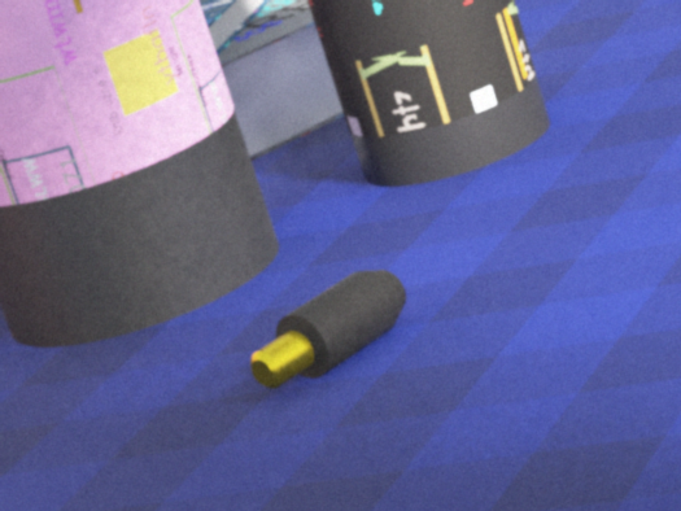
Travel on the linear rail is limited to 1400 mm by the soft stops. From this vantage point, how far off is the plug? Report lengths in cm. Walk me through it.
True size ~ 1.6 cm
Opposite edges: (309, 301), (347, 359)
Size in pixels = sqrt((347 - 309)**2 + (359 - 301)**2) = 69 px
Focal length ~ 2940 px
Depth = focal length * true size / size in pixels = 2940 * 1.6 / 69 = 68.2 cm
